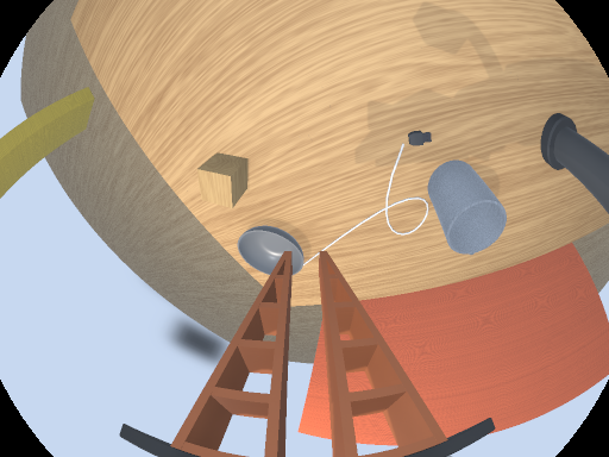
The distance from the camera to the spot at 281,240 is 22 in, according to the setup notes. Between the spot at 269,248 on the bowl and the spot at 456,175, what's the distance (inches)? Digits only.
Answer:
19.3
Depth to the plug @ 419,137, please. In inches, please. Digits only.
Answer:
11.8
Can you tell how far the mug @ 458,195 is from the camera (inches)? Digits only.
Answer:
10.3
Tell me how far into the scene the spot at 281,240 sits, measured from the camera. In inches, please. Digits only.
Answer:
22
